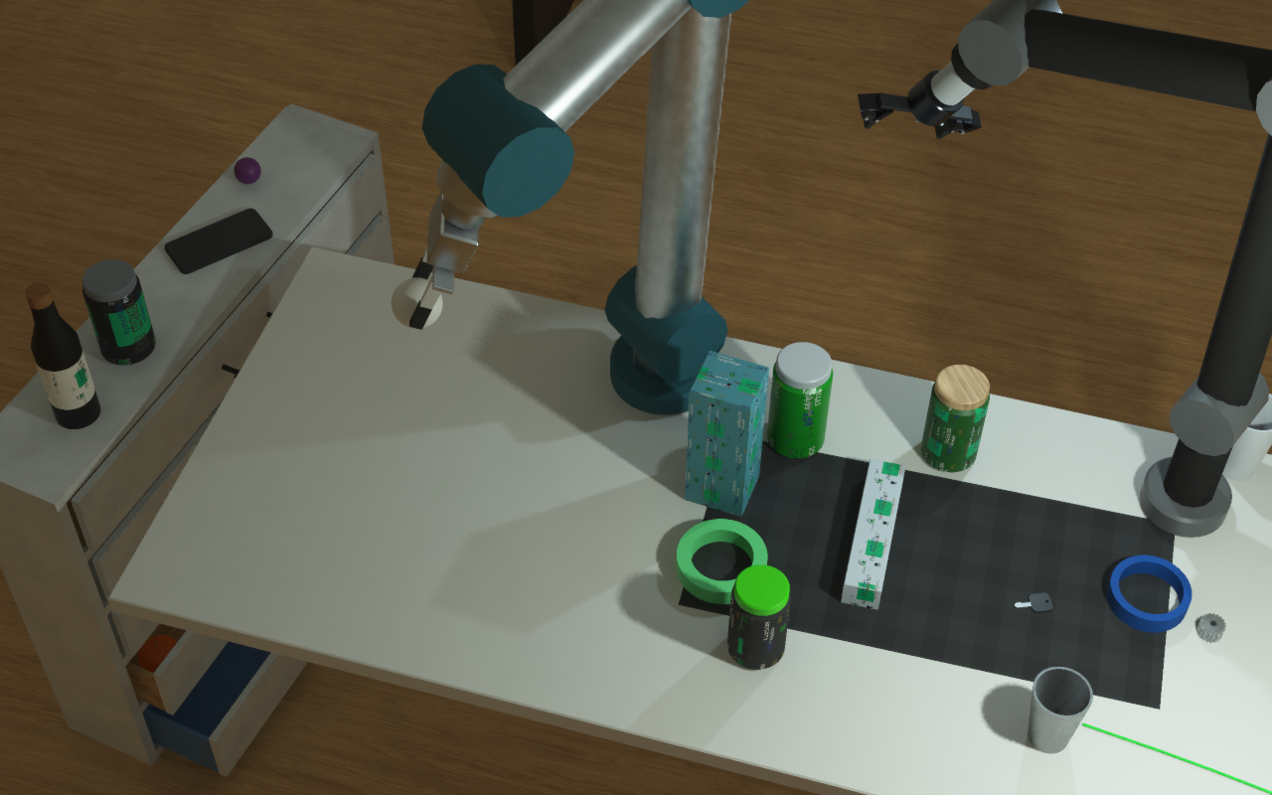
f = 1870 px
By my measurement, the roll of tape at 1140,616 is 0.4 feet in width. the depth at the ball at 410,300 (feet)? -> Roughly 8.8 feet.
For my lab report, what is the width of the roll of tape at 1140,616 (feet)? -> 0.4 feet.
